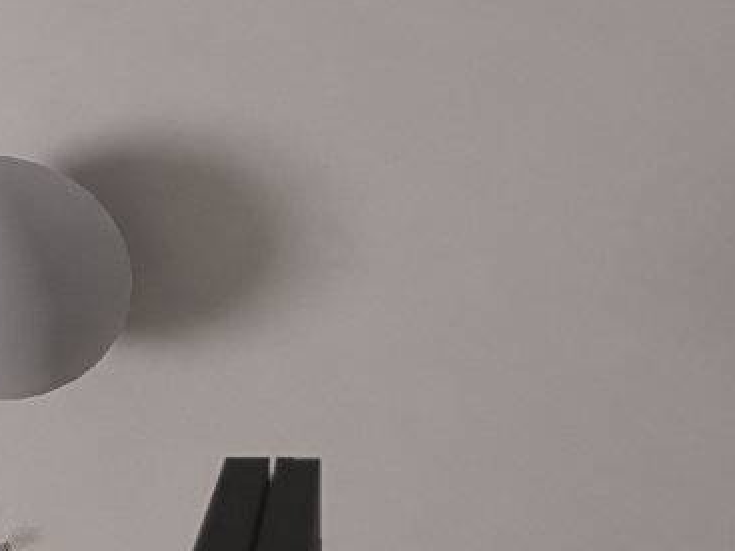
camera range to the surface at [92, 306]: 14.8 centimeters
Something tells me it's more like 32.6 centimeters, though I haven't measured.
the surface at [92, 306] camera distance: 14.8 centimeters
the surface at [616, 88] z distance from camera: 18.4 centimeters
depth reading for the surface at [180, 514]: 20.8 centimeters
